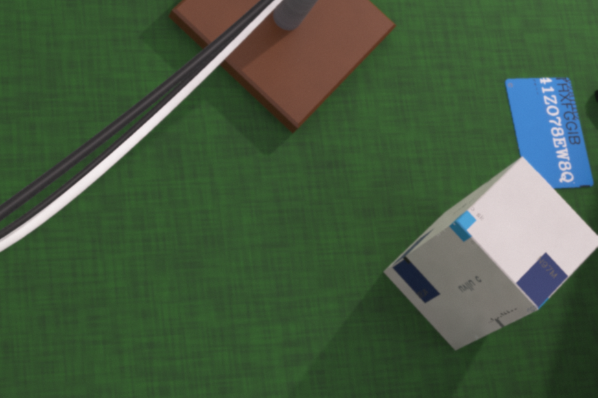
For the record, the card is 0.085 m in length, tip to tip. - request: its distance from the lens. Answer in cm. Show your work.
Actual span ≈ 8.5 cm (from the question)
Edges: (536, 78), (561, 188)
Span in pixels = √((561 − 536)² + (188 − 78)²) = 113 px
Focal length ≈ 1400 px
Depth = focal length × actual span / span in pixels = 1400 × 8.5 / 113 = 105.3 cm
